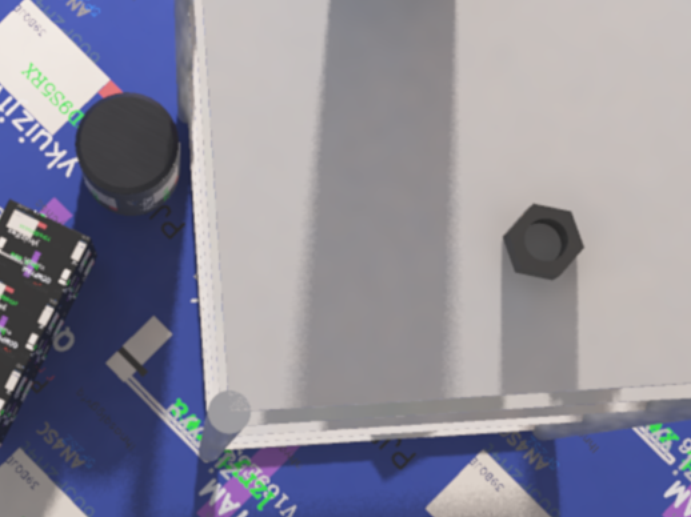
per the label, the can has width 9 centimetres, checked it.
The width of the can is 9 centimetres.
